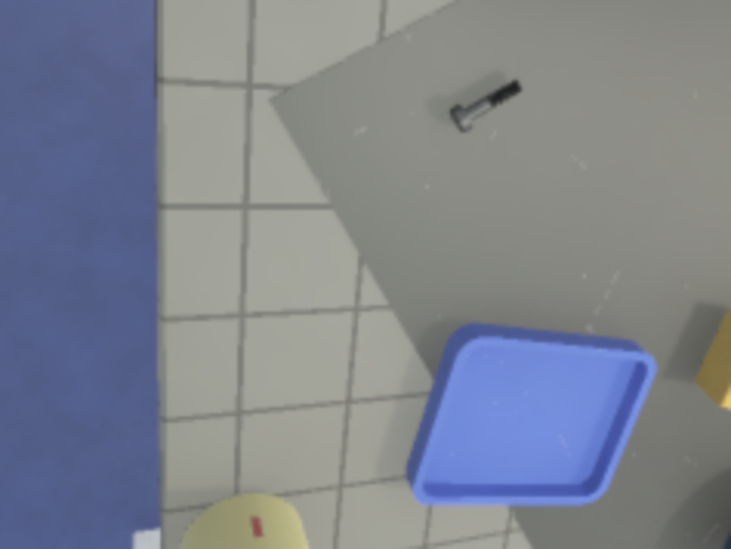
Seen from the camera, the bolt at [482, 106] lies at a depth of 0.331 m.
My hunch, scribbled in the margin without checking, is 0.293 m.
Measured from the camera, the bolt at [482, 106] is 0.331 m away.
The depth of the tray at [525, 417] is 0.415 m.
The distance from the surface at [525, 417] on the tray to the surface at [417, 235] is 0.12 m.
